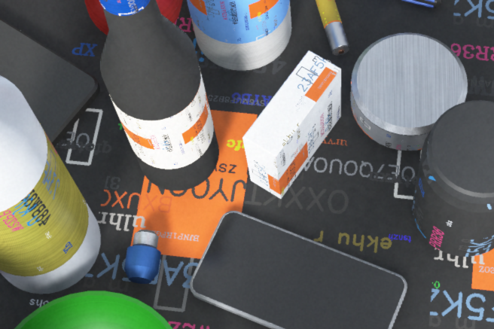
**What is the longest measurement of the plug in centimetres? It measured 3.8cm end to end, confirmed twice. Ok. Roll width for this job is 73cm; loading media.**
3.8

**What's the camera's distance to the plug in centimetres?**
71.9

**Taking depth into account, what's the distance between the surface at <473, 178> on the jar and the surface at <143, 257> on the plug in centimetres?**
23.7

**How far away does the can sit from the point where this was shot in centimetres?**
75.5

